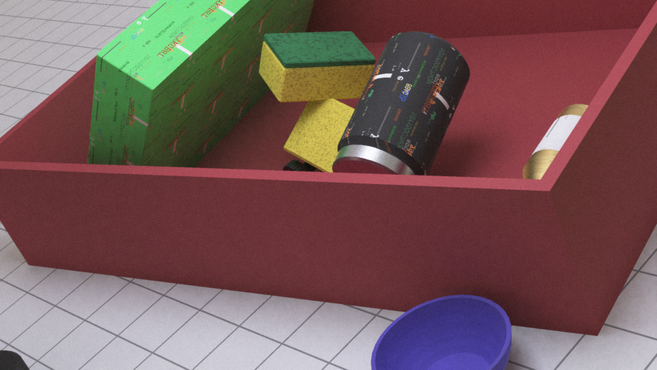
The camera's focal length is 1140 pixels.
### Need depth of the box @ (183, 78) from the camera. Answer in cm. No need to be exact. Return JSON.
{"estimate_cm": 98}

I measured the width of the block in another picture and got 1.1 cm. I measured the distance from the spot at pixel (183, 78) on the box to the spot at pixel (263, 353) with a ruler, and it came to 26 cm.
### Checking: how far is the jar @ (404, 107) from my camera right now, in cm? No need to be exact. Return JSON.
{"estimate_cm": 88}

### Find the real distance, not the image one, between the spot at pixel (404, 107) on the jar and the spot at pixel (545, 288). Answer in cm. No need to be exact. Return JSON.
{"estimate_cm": 20}

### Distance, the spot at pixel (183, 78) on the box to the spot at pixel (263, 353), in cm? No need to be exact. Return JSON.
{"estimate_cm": 26}

